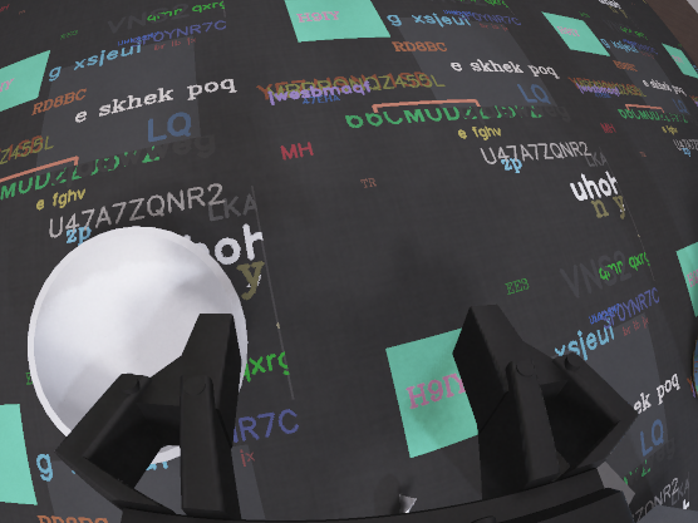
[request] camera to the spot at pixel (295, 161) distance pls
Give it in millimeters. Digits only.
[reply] 169
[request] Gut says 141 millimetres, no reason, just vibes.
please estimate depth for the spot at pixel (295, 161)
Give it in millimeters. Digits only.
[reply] 169
